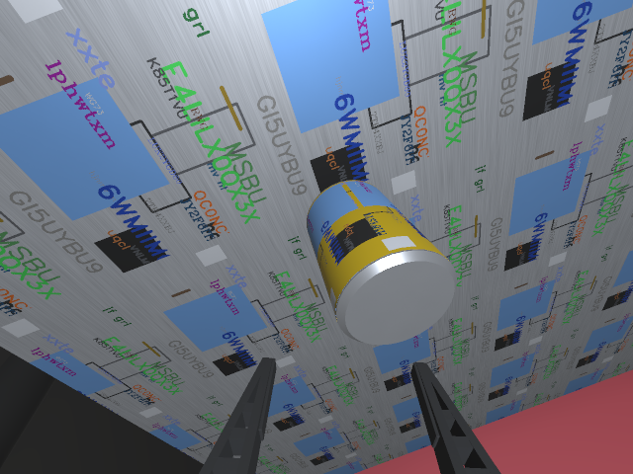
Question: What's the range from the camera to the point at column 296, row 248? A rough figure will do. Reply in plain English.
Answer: Its depth is about 26 cm.

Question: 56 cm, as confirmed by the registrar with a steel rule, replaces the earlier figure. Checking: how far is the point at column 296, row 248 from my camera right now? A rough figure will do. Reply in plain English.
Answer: 56 cm from the camera.

